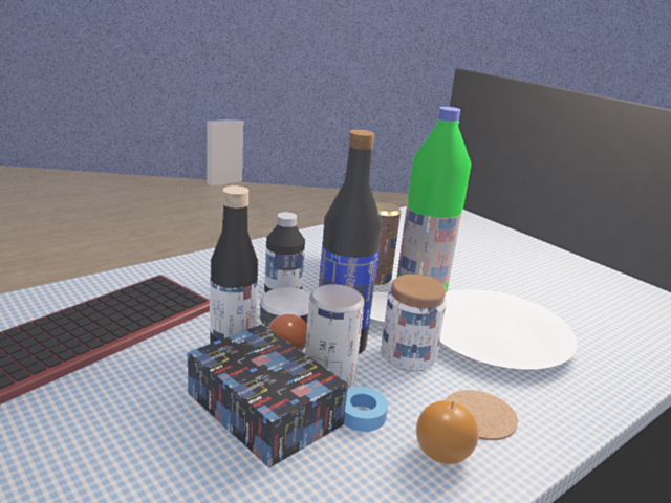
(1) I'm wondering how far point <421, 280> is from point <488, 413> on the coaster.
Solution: From point <488, 413> on the coaster to point <421, 280> it is 0.189 metres.
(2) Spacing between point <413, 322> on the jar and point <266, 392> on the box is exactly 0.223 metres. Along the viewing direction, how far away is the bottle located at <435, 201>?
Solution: The bottle located at <435, 201> sits 0.904 metres from the camera.
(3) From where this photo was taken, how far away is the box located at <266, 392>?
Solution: Measured from the camera, the box located at <266, 392> is 0.643 metres away.
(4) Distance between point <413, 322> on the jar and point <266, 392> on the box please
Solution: Between point <413, 322> on the jar and point <266, 392> on the box, the distance is 0.223 metres.
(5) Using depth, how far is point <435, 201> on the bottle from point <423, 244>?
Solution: A straight line from point <435, 201> on the bottle to point <423, 244> would be 0.073 metres long.
